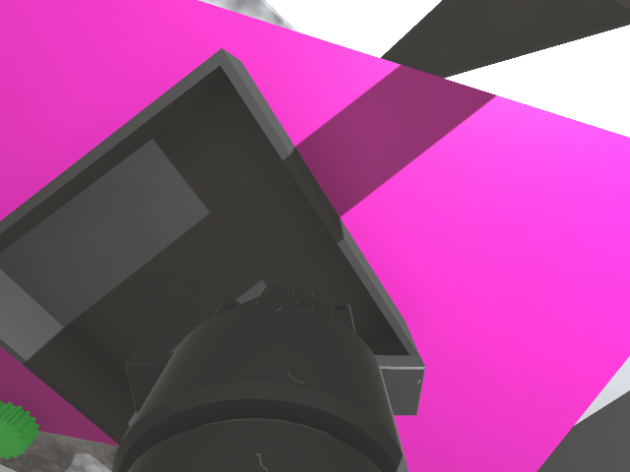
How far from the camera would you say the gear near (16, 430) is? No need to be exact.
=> 29 centimetres
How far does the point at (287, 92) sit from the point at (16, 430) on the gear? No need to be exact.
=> 38 centimetres
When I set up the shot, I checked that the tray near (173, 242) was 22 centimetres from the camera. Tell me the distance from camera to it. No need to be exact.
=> 22 centimetres
